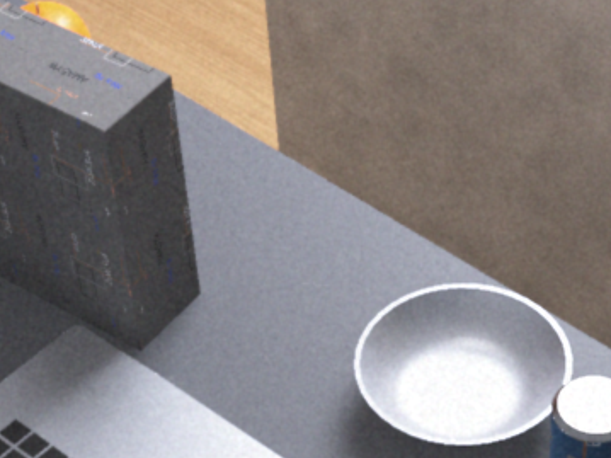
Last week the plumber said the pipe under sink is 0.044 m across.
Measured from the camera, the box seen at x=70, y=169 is 1.4 m away.
